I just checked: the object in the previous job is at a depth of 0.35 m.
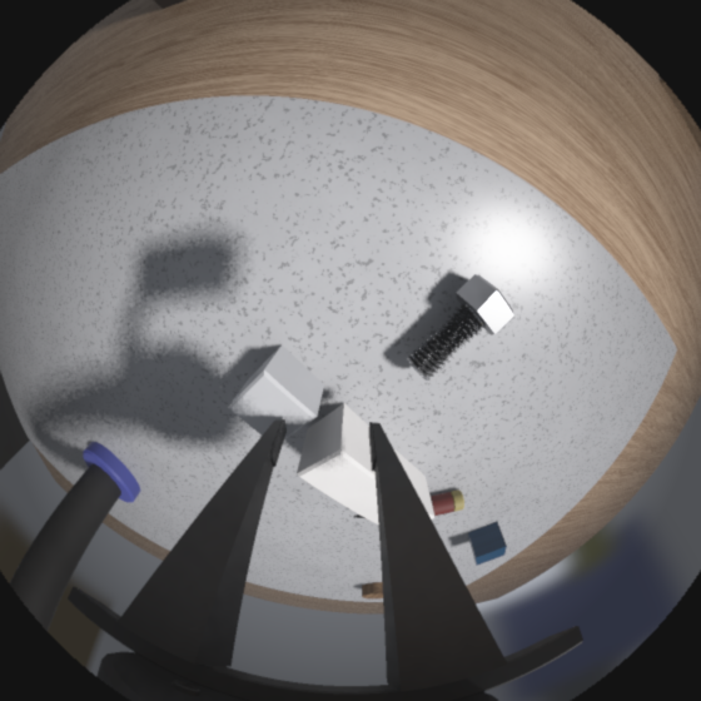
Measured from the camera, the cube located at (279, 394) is 0.105 m away.
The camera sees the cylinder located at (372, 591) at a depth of 0.26 m.
